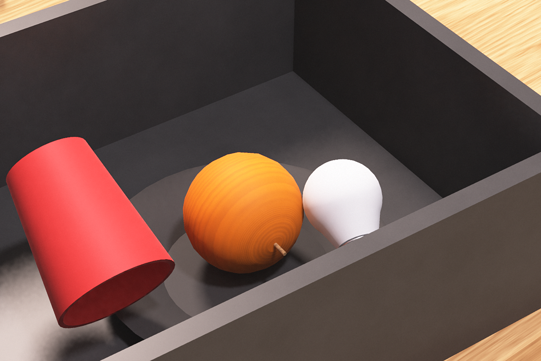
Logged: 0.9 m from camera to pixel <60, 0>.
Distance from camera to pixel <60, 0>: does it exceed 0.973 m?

Nope

